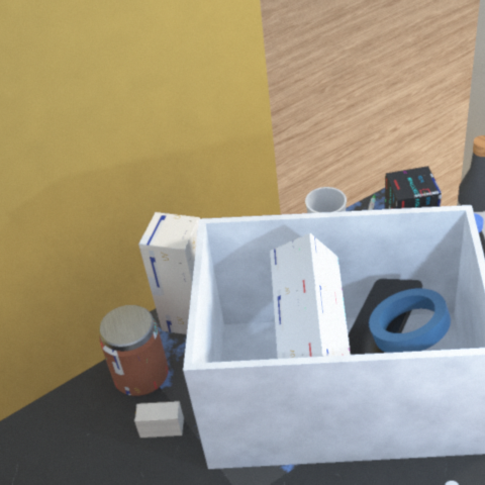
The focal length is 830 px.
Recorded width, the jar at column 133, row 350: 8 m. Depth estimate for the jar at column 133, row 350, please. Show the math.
8 m can't be right, so I'll go by the picture.
Real size ≈ 7.8 cm
Edge pixels: (106, 359), (161, 340)
Size in the image = √((161 - 106)² + (359 - 340)²) = 58 px
Distance = focal length × real size / size in the image = 830 × 7.8 / 58 = 111.6 cm
